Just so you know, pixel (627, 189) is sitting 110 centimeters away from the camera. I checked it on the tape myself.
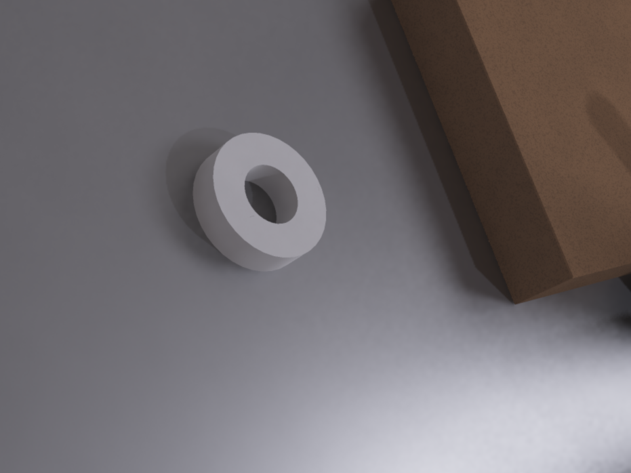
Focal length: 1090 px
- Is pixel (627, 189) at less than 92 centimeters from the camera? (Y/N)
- N
